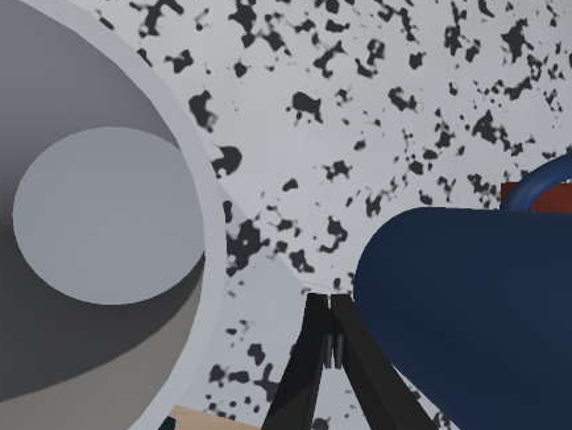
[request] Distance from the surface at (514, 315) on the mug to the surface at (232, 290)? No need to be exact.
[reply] 10 cm
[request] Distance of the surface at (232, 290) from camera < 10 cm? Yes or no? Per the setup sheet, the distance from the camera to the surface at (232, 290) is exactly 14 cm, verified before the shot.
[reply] No
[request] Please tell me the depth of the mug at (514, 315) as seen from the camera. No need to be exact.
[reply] 7 cm
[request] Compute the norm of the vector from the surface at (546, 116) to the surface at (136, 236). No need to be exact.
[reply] 23 cm
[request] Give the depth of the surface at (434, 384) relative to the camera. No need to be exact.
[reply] 10 cm
